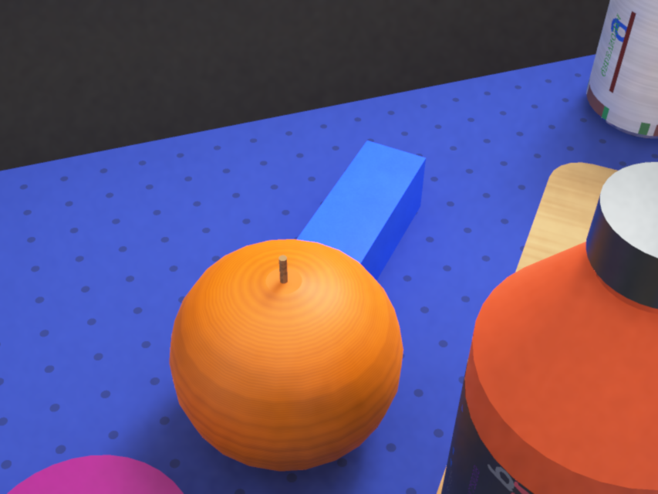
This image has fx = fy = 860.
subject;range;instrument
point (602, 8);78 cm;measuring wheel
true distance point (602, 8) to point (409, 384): 52 cm
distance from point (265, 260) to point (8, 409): 15 cm
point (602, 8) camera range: 78 cm
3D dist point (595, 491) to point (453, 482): 7 cm
